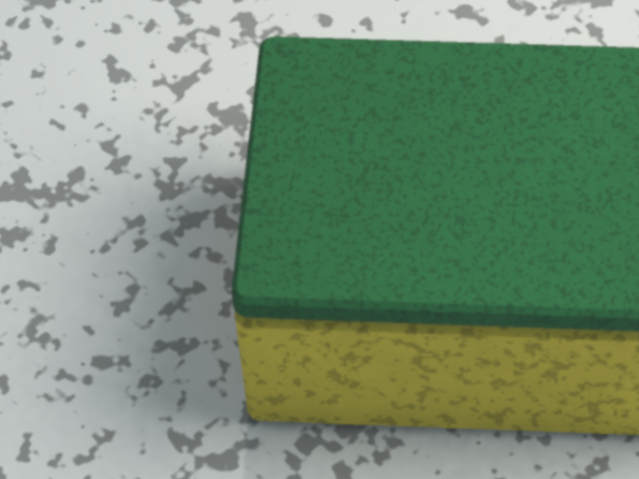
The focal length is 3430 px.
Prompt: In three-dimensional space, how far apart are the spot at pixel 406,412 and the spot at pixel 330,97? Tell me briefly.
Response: I'd say 5.7 cm.

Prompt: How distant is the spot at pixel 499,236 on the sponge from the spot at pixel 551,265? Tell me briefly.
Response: roughly 1.1 cm

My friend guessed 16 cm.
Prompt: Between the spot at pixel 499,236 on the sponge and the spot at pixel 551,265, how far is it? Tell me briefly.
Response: I'd say 1.1 cm.

